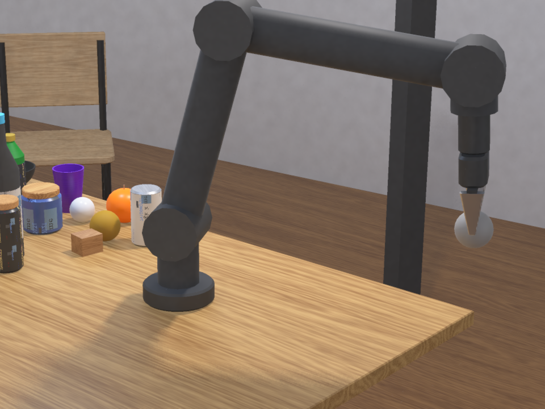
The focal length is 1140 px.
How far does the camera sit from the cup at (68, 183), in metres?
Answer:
Looks like 2.59 m.
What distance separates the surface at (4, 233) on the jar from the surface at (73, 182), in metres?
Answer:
Looks like 0.39 m.
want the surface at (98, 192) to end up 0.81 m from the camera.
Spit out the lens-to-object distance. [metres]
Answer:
Estimated at 5.28 m.
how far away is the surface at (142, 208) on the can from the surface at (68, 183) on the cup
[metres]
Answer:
Approximately 0.29 m.
